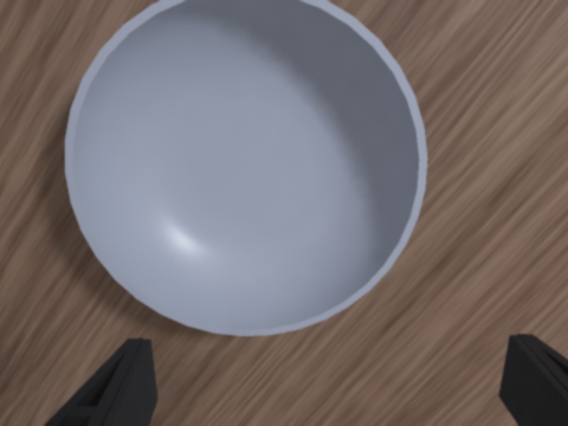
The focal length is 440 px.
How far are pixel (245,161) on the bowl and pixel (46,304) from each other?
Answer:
Pixel (245,161) on the bowl and pixel (46,304) are 12.2 cm apart.
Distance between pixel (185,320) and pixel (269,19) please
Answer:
Between pixel (185,320) and pixel (269,19), the distance is 12 cm.
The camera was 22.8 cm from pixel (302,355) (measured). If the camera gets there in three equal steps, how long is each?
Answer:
That comes to 7.6 cm.
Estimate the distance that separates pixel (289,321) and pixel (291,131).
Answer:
Measured in 3D, the distance from pixel (289,321) to pixel (291,131) is 7.9 cm.
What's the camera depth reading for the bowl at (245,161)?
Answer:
Measured from the camera, the bowl at (245,161) is 19.2 cm away.
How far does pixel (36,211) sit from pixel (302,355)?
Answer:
Between pixel (302,355) and pixel (36,211), the distance is 14.6 cm.
